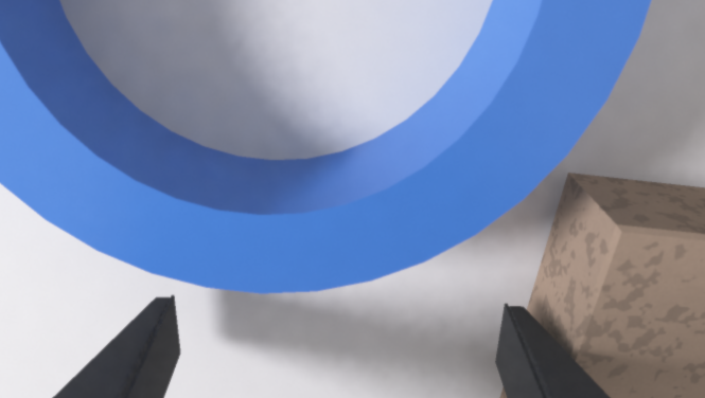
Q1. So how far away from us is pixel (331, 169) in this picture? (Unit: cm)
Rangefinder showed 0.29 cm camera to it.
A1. 0.29 cm can't be right. It looks like about 11.1 cm.

